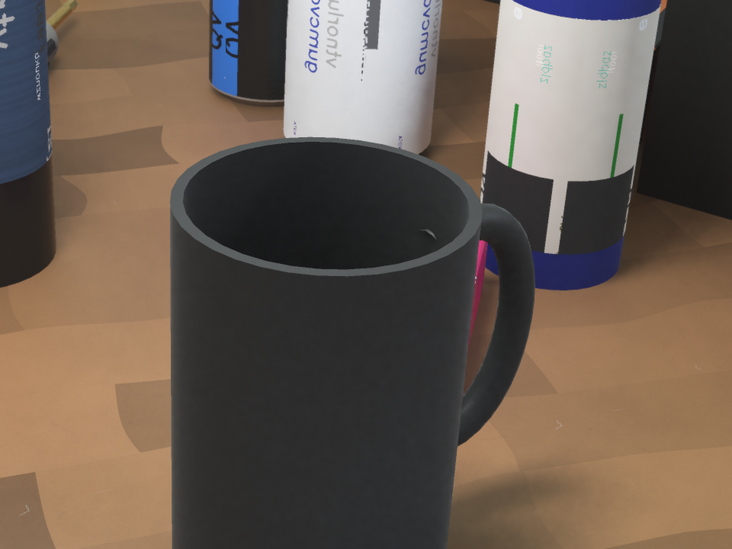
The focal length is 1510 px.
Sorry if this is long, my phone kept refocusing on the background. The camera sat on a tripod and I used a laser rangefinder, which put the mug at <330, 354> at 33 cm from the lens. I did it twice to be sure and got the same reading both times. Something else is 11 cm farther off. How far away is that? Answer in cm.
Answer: 44
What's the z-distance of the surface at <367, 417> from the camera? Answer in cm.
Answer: 34
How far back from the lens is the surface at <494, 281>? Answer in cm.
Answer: 54.9
